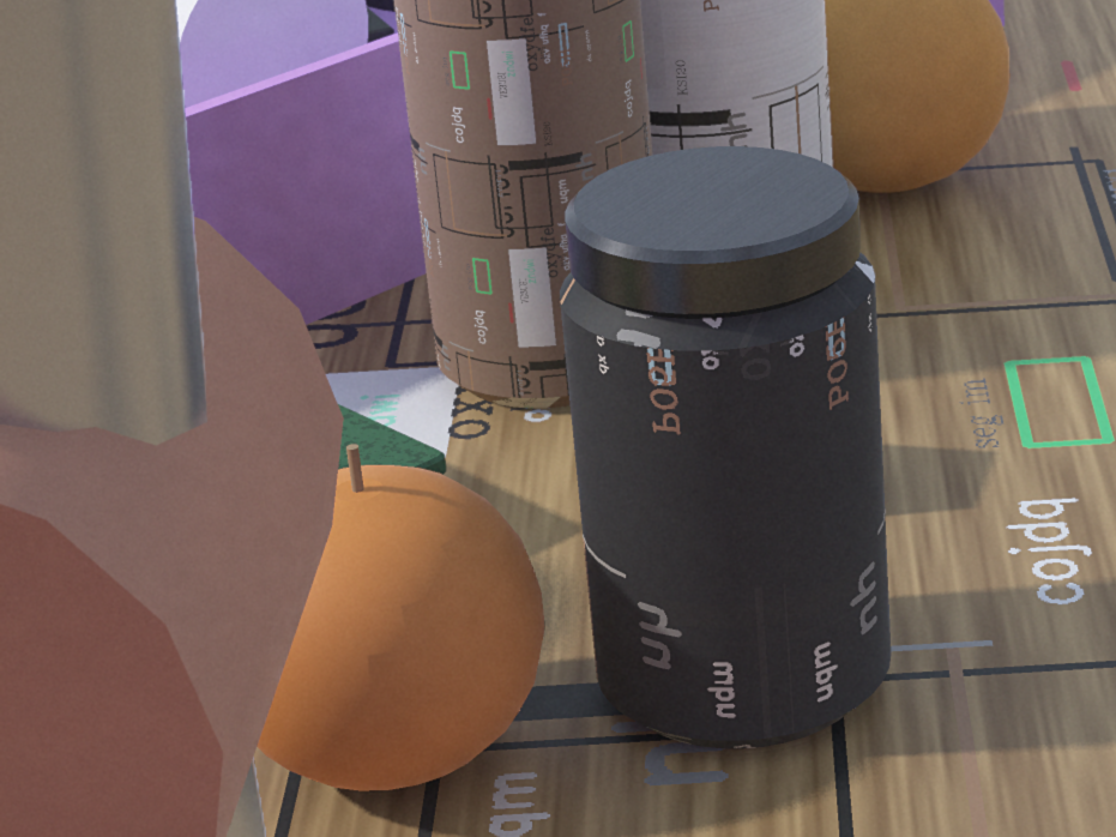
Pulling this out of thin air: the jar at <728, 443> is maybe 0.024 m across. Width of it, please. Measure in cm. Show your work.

Distance from the camera ≈ 60.5 cm
Opposite edges: (575, 459), (881, 435)
Size in the image = √((881 − 575)² + (459 − 435)²) = 307 px
Focal length ≈ 2830 px
True size = distance from the camera × size in the image / focal length = 60.5 × 307 / 2830 = 6.6 cm
